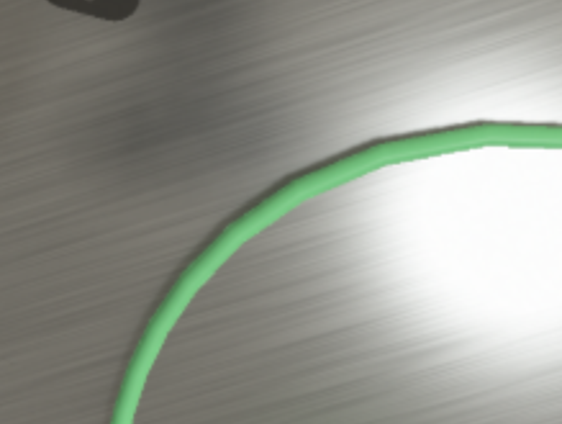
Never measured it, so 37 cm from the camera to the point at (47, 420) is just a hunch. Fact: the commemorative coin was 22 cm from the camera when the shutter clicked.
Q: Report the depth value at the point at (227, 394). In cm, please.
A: The depth is 27.5 cm.
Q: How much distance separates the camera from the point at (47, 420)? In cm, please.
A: Close to 27.2 cm.
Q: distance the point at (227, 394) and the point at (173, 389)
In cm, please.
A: That's roughly 1.7 cm.
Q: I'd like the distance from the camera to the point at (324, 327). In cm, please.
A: Looks like 27.2 cm.
